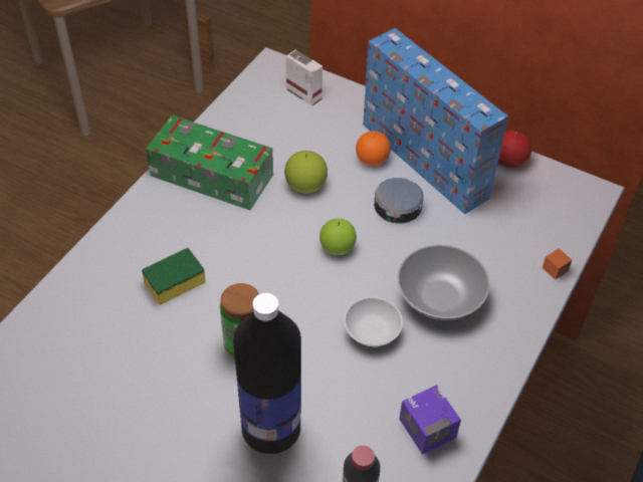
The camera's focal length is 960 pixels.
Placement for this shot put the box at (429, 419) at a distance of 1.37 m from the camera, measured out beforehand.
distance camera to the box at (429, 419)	1.37 m.
